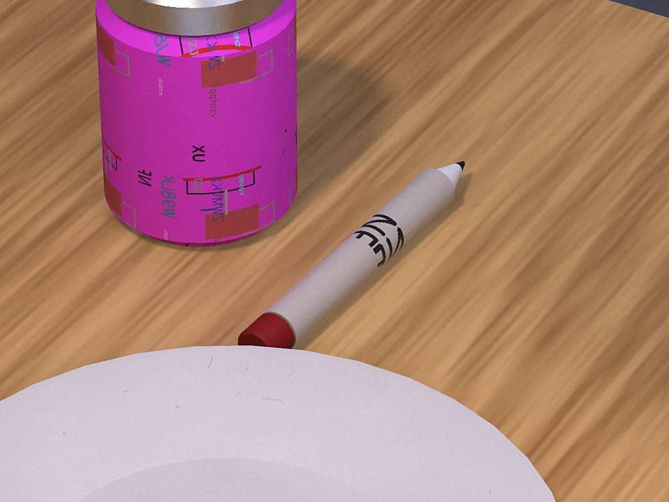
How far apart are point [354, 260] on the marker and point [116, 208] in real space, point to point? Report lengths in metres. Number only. 0.093
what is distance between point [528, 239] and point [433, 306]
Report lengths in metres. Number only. 0.053
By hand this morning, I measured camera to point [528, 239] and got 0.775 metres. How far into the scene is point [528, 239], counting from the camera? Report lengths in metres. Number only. 0.775
